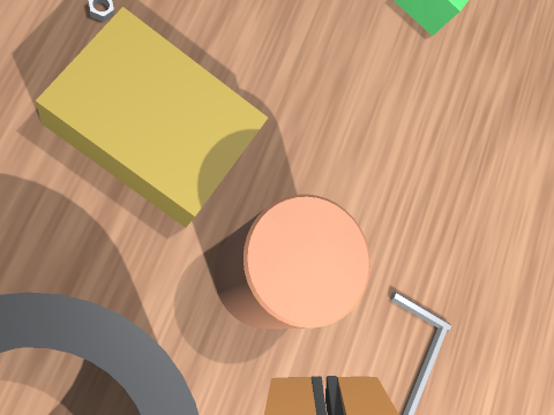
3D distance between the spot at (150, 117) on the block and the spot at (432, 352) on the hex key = 15.8 cm
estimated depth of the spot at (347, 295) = 20.3 cm
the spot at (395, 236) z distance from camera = 27.5 cm
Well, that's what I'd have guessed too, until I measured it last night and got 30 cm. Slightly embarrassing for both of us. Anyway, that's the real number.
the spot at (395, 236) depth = 30 cm
